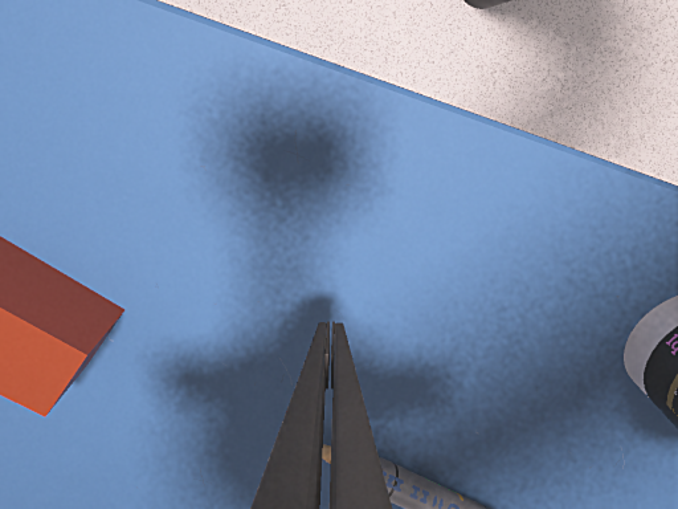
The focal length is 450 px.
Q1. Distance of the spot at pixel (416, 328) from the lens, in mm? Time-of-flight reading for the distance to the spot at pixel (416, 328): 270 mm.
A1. 270 mm

